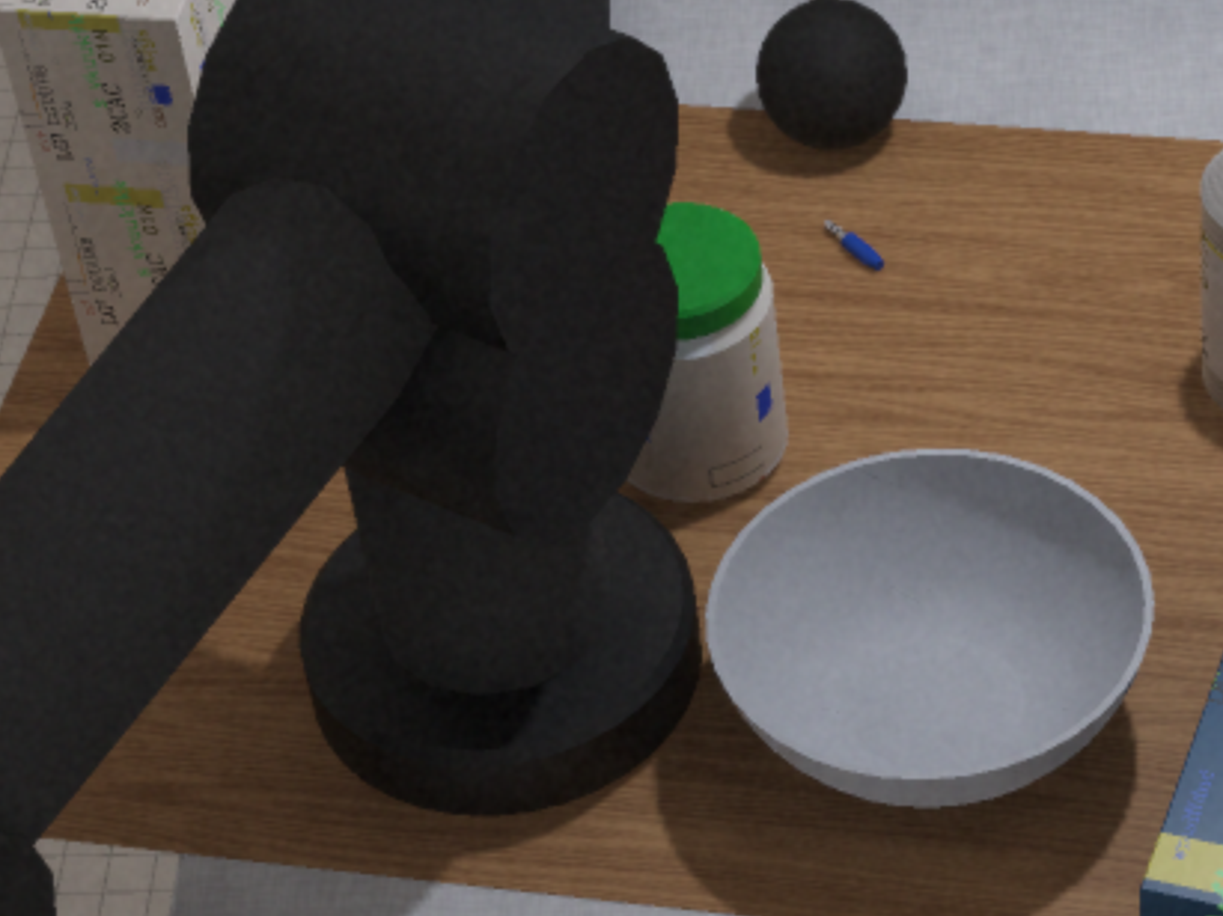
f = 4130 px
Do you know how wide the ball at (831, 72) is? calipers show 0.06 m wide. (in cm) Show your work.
Physical size ≈ 6.0 cm, as given
No estimate is needed, so the answer is 6.0 cm.
